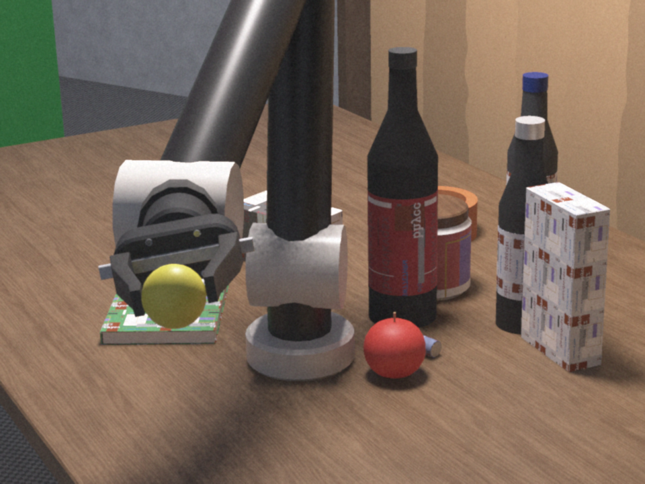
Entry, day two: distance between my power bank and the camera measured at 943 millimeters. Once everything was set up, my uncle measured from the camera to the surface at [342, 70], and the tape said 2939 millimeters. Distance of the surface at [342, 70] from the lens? 2939 millimeters
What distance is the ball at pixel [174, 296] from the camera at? 807 millimeters
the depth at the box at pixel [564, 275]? 1337 millimeters
